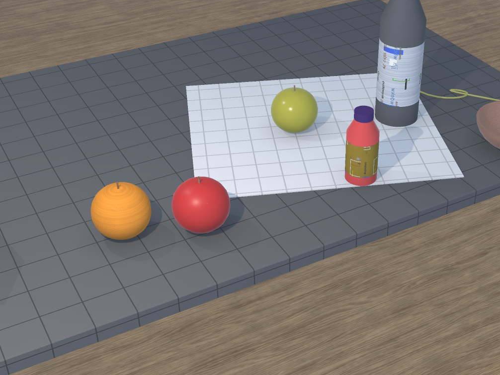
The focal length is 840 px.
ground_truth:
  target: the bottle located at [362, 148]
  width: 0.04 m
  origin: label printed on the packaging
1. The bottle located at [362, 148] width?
0.04 m
